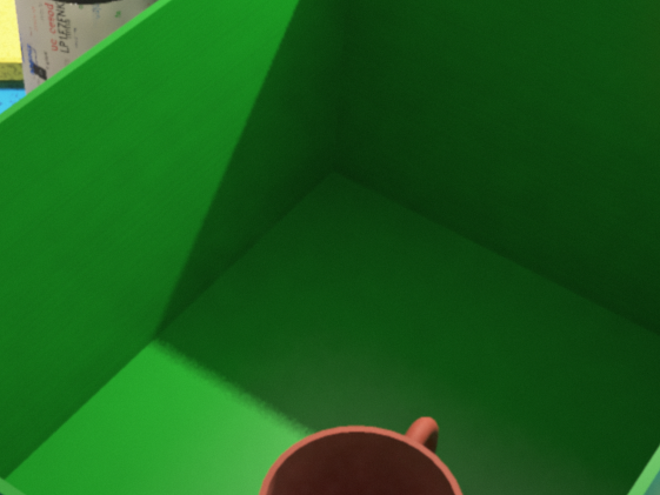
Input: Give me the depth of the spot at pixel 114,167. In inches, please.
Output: ~26.1 inches
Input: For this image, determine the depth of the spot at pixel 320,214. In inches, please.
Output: ~33.7 inches
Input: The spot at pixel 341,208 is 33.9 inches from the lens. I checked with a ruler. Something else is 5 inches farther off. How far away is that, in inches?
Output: 38.9 inches
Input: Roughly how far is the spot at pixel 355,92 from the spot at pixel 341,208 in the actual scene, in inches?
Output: ~3 inches
